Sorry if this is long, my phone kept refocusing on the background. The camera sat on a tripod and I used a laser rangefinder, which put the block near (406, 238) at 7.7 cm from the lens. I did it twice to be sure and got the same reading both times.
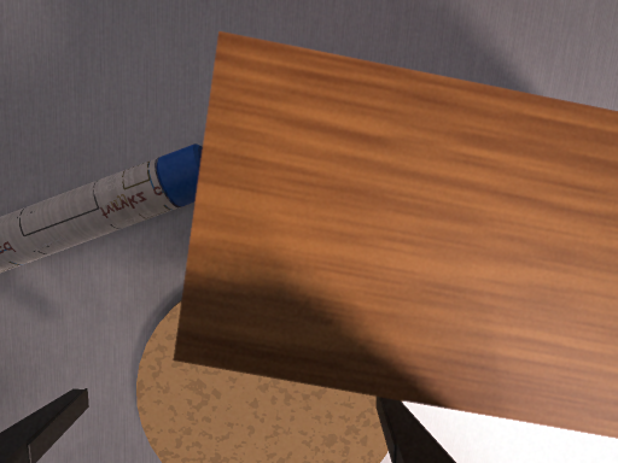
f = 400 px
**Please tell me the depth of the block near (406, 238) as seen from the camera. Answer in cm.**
7.7 cm

